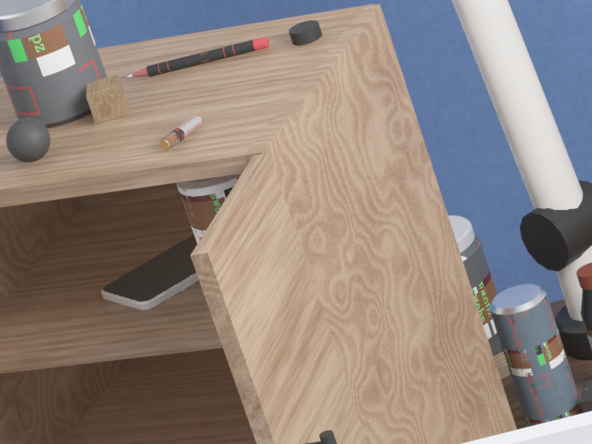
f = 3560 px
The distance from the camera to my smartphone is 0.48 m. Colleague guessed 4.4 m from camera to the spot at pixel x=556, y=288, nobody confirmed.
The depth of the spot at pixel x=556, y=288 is 3.84 m.
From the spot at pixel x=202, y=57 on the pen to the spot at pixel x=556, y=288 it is 0.94 m.
